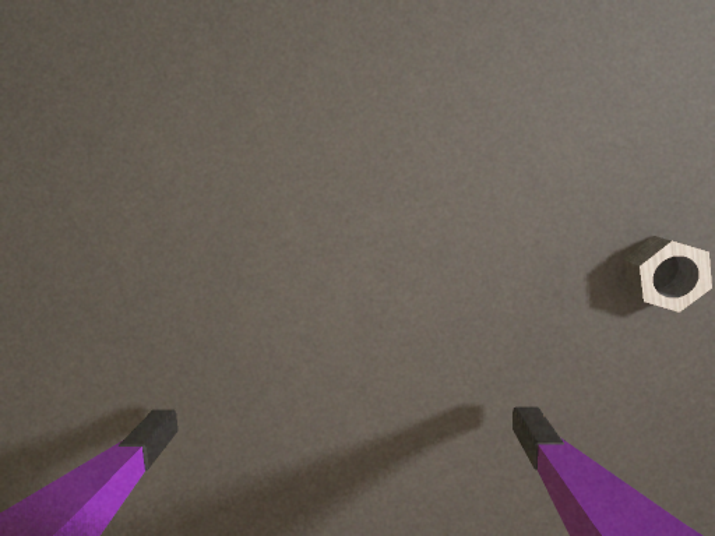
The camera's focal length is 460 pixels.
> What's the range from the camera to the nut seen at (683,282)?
About 117 mm.
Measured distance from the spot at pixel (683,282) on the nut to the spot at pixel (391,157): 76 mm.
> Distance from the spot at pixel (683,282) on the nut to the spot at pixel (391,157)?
76 mm.
